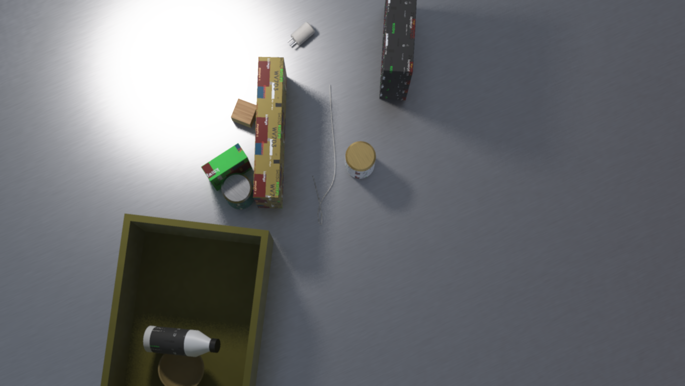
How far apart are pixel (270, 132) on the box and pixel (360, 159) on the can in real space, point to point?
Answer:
0.21 metres
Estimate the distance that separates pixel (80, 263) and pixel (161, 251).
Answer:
0.18 metres
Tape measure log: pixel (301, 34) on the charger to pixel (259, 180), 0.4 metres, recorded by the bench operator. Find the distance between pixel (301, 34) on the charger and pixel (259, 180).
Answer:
0.4 metres
